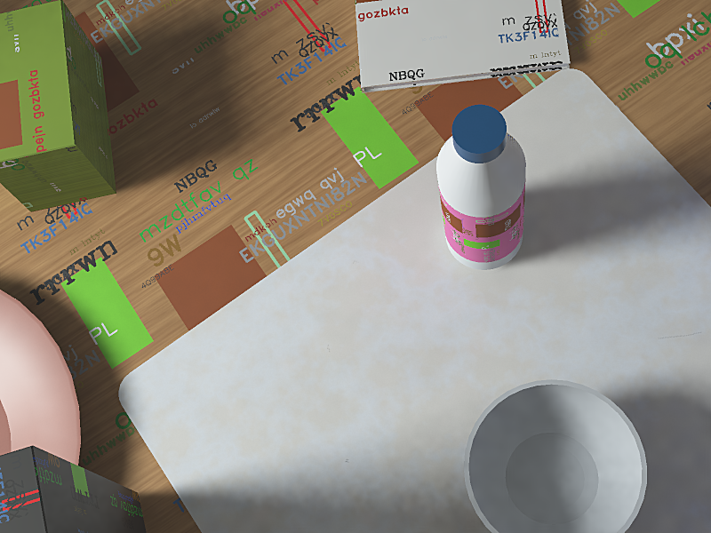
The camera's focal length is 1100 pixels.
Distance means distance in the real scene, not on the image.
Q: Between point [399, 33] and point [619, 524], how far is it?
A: 380mm
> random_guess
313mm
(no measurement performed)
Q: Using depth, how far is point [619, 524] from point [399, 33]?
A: 380mm
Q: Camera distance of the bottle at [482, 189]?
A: 629mm
